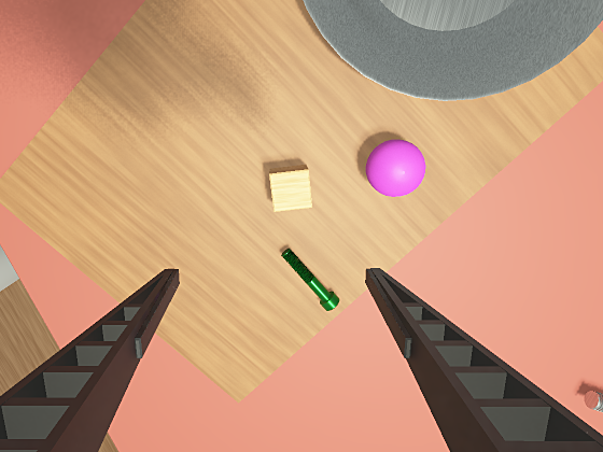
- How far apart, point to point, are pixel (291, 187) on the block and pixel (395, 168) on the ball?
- 8 cm
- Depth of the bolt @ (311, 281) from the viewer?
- Somewhere near 36 cm.
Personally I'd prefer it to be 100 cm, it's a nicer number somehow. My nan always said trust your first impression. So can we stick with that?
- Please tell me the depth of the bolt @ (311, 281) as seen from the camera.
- Approximately 36 cm.
